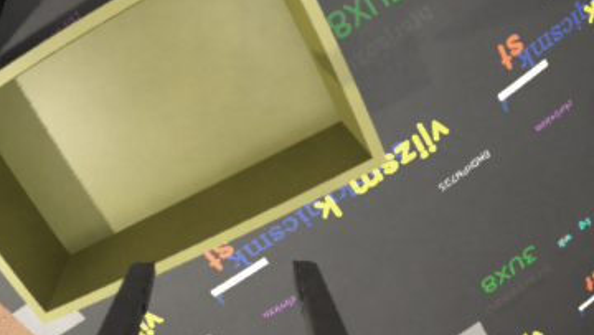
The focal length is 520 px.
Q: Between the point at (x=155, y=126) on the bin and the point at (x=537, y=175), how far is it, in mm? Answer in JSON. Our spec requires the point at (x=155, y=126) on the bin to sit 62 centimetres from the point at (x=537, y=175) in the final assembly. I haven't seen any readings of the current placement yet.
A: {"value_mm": 235}
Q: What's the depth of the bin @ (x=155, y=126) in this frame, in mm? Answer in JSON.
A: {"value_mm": 255}
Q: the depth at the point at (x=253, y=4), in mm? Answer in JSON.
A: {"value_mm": 241}
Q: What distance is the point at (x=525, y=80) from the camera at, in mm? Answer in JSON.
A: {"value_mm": 284}
